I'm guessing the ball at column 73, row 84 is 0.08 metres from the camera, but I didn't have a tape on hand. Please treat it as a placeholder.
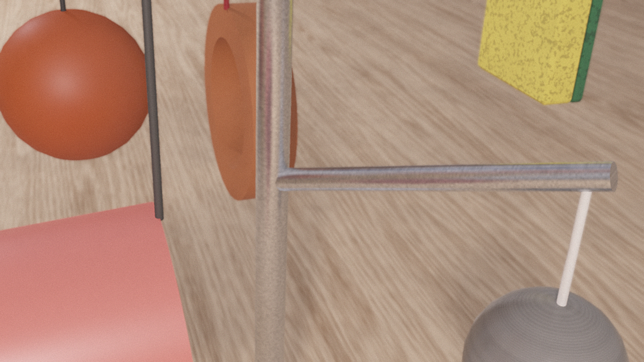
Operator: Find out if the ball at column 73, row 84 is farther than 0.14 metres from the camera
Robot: yep
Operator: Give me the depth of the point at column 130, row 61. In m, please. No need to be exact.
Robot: 0.31 metres
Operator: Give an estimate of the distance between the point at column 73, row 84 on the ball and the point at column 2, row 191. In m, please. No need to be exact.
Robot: 0.53 metres
